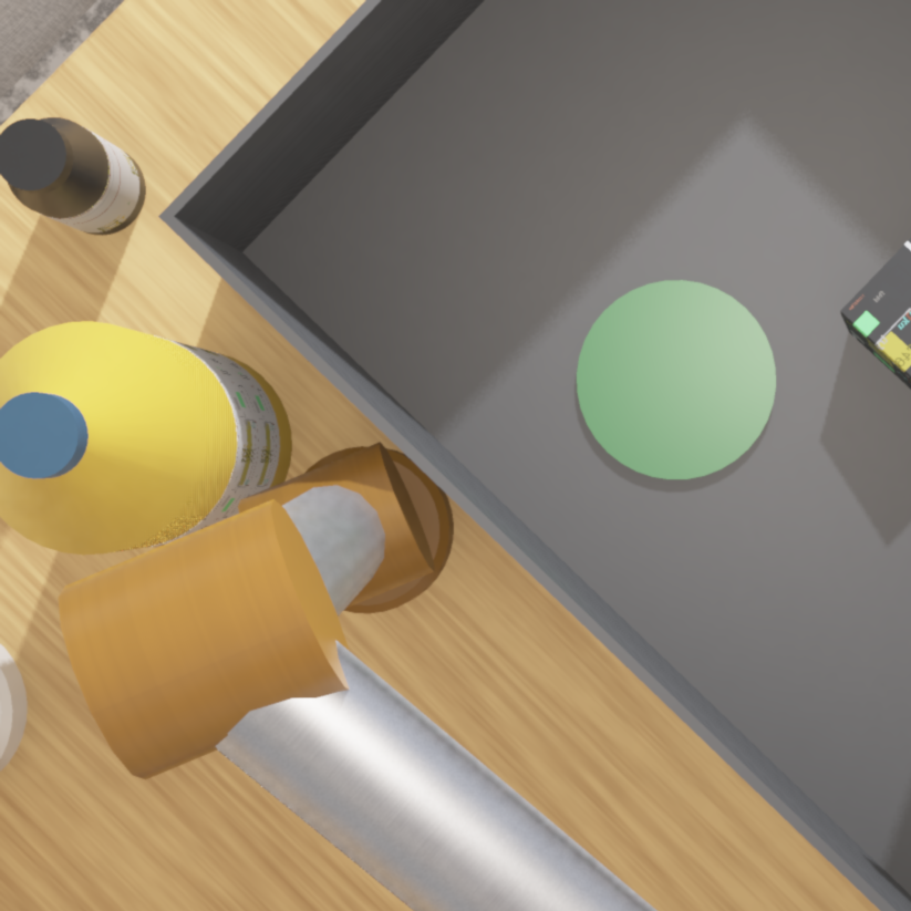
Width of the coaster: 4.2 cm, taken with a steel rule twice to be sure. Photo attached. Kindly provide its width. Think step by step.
Actual span = 4.2 cm (from the question)
Answer: 4.2 cm
